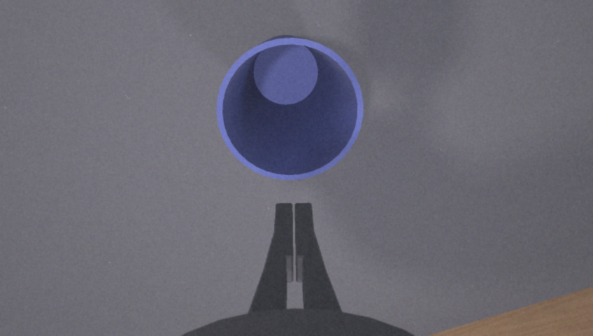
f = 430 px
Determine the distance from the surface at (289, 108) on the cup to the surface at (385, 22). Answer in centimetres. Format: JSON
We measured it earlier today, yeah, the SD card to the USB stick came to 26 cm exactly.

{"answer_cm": 9.2}

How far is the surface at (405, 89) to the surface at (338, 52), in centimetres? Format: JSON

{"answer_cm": 5.9}

